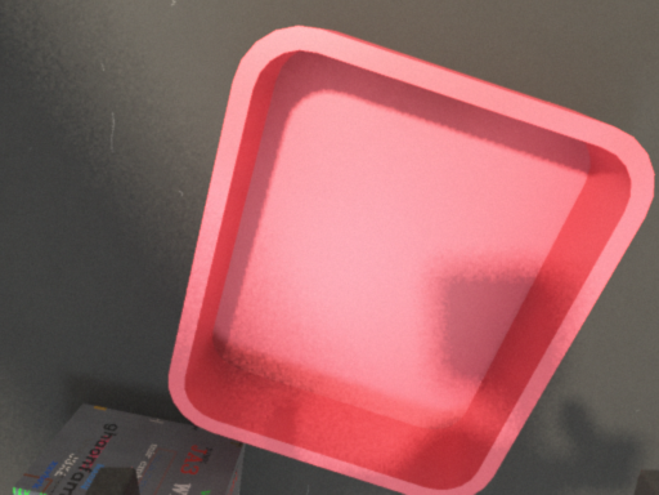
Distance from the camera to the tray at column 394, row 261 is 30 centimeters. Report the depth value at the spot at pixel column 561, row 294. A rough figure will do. The distance from the camera to the spot at pixel column 561, row 294 is 26 centimeters.
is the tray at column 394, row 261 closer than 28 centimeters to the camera no
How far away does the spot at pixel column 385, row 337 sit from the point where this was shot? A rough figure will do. In camera coordinates, the spot at pixel column 385, row 337 has a depth of 32 centimeters.
